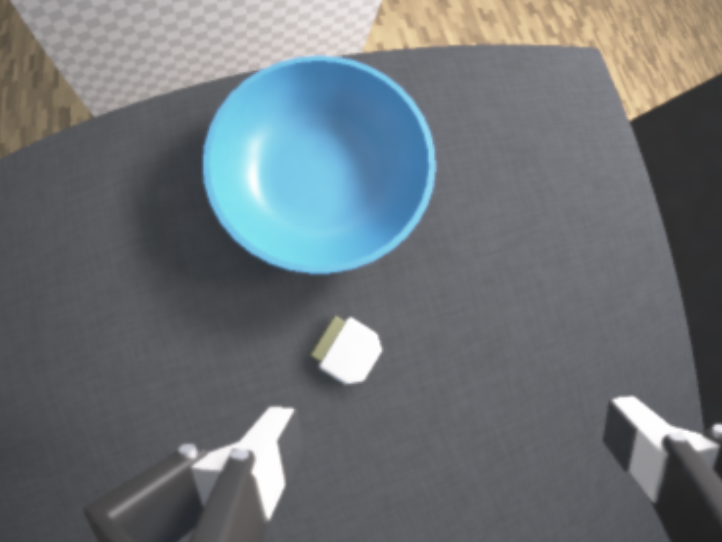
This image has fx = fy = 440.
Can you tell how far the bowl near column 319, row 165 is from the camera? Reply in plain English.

It's about 21.7 centimeters away.

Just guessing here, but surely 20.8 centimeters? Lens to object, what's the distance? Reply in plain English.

21.7 centimeters, roughly.

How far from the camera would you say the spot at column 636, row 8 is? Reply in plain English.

About 133 centimeters from the camera.

